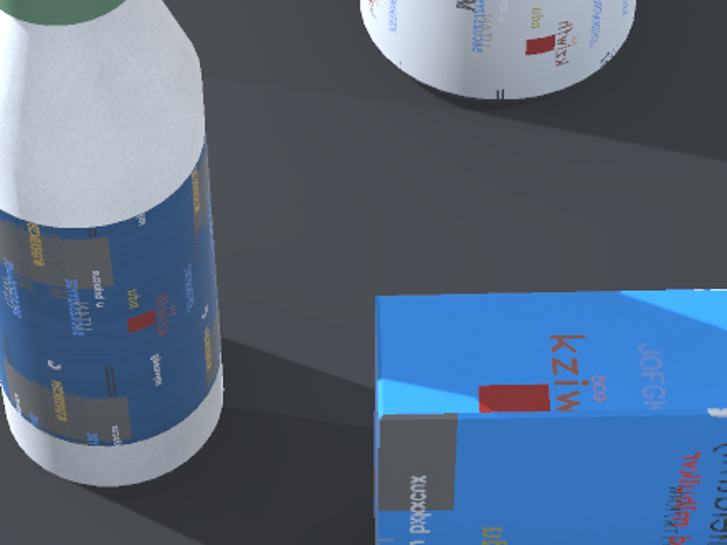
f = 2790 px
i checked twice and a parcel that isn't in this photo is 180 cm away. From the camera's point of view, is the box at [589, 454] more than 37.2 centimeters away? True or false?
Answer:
True.
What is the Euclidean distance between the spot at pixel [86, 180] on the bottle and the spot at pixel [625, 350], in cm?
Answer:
10.5 centimeters.
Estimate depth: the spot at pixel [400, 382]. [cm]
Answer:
51.6 centimeters.
